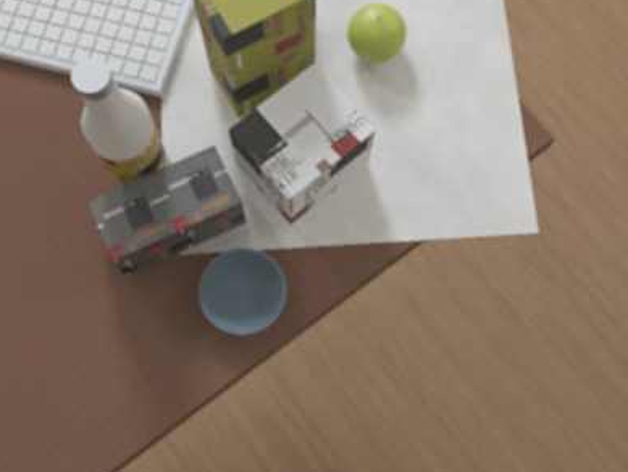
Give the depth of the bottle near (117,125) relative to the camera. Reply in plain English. Close to 73.1 centimetres.
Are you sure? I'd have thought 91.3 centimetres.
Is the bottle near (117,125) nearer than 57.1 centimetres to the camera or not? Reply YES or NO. NO
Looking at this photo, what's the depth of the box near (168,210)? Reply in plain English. Roughly 81.2 centimetres from the viewpoint.
